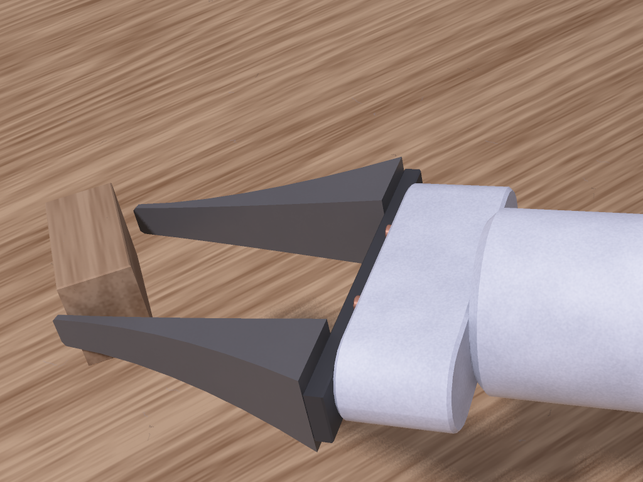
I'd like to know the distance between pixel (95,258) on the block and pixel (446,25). ~47.4 centimeters.
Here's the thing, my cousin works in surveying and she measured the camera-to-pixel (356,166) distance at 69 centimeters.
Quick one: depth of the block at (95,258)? ~35.1 centimeters.
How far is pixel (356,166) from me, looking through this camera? 69 centimeters.
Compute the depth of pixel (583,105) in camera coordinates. ~72.3 centimeters.
